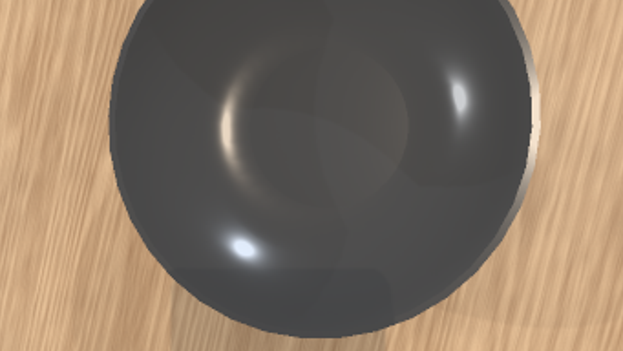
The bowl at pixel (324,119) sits 37 cm from the camera.
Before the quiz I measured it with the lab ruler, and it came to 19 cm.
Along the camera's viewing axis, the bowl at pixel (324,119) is 19 cm out.
